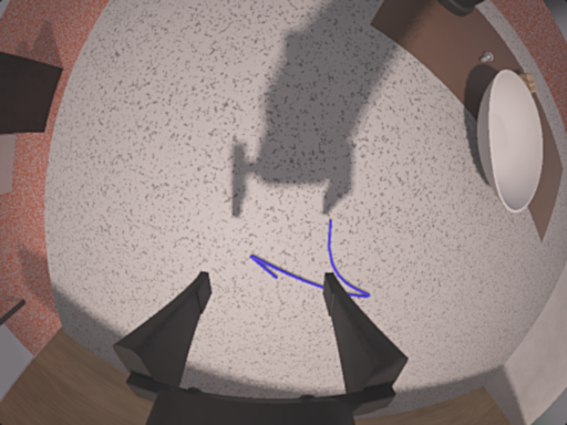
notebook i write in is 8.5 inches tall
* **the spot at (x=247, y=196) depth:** 8 inches
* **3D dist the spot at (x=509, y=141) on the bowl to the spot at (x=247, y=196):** 15 inches
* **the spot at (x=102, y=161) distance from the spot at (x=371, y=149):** 11 inches
